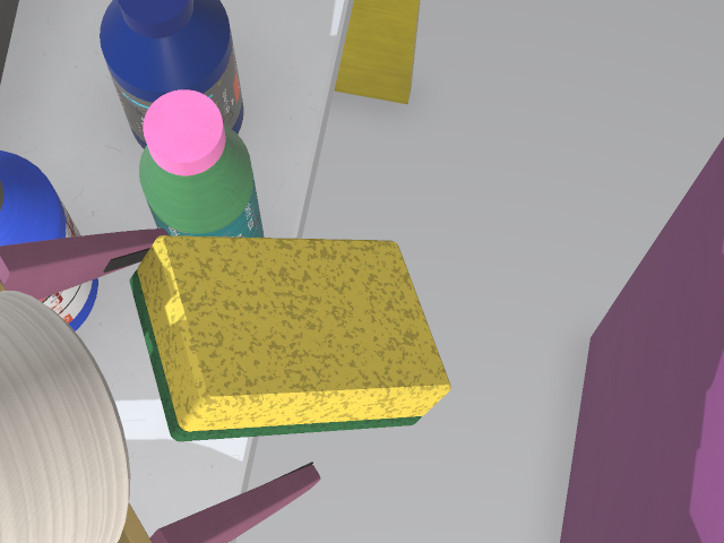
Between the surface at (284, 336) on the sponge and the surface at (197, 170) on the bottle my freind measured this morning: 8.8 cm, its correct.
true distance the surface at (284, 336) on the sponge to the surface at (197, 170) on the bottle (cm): 8.8
